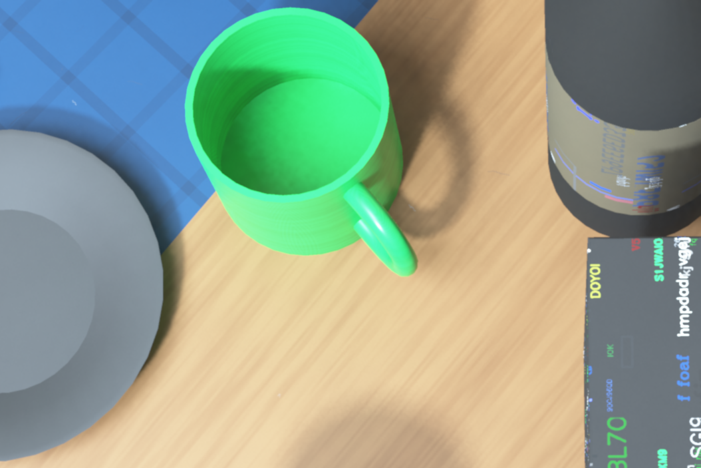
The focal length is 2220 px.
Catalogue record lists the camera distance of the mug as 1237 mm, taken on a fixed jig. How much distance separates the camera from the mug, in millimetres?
1237
